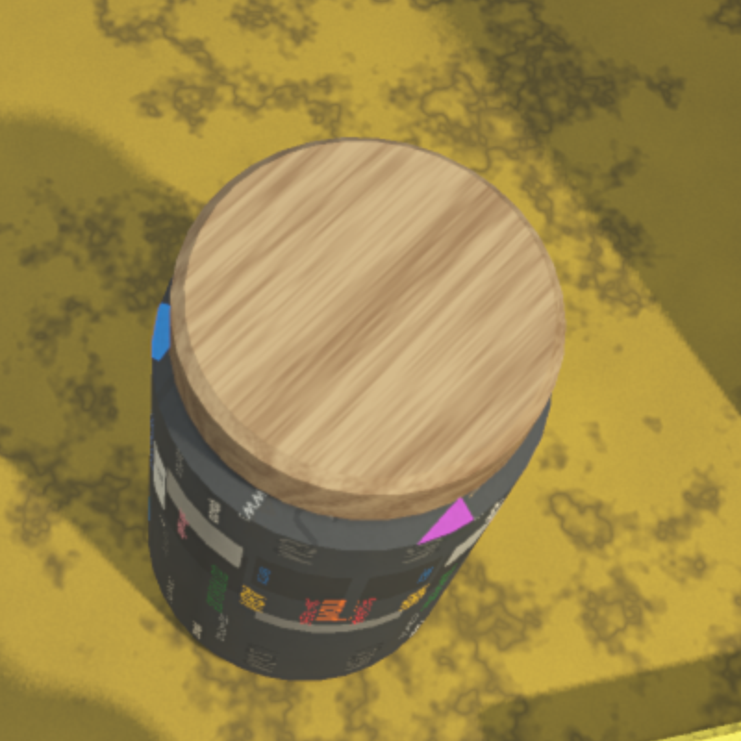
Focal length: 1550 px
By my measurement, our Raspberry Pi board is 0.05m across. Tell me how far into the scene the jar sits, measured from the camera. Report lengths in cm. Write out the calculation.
Real span ≈ 6.1 cm
Opposite edges: (153, 348), (524, 472)
Span in pixels = √((524 − 153)² + (472 − 348)²) = 391 px
Depth = focal length × real span / span in pixels = 1550 × 6.1 / 391 = 24.2 cm
